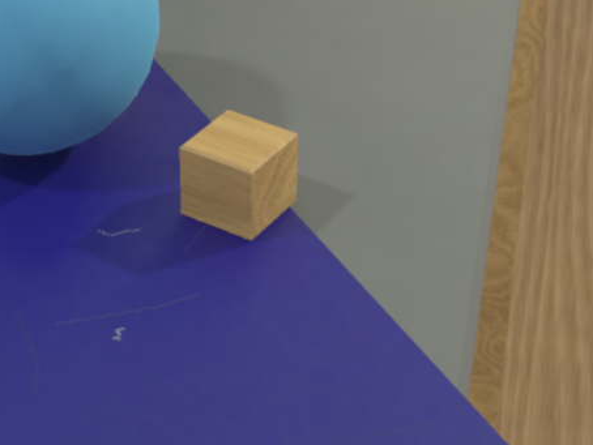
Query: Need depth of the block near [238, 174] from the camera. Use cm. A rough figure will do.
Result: Its depth is about 38 cm.
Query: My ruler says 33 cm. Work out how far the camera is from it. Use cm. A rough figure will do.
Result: Depth: 33 cm.
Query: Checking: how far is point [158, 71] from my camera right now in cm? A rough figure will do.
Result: The depth is 39 cm.
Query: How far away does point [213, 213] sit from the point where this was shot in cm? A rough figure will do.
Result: The camera is 34 cm from point [213, 213].
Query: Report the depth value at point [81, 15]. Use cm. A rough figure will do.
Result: That's 33 cm.
